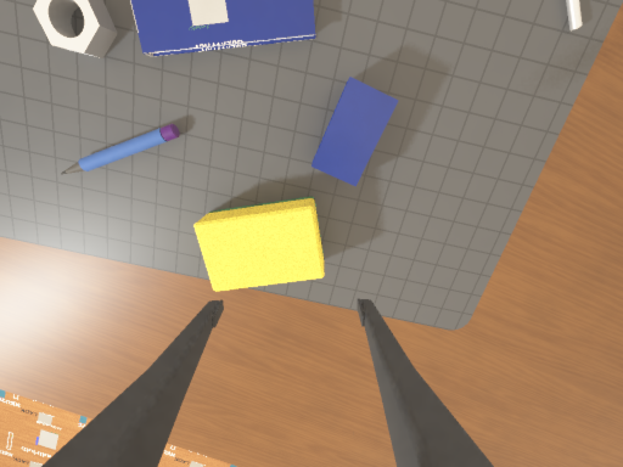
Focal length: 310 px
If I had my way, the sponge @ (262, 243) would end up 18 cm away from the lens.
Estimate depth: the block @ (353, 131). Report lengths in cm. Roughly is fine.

22

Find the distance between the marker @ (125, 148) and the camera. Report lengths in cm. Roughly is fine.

25

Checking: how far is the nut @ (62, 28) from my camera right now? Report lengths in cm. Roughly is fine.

22

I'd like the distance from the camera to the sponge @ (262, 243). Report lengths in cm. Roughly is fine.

24

